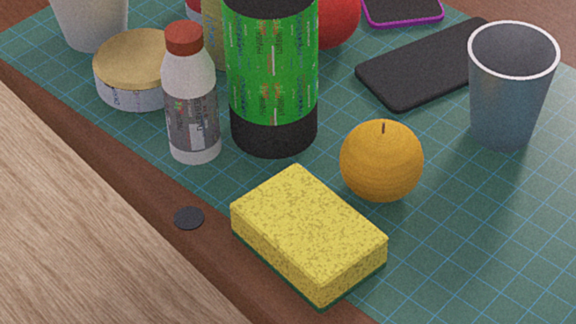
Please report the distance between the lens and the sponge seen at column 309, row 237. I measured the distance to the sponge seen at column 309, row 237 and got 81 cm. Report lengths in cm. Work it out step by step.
Depth ≈ 81.0 cm (from the question)
There's nothing to calculate: the depth is 81.0 cm.
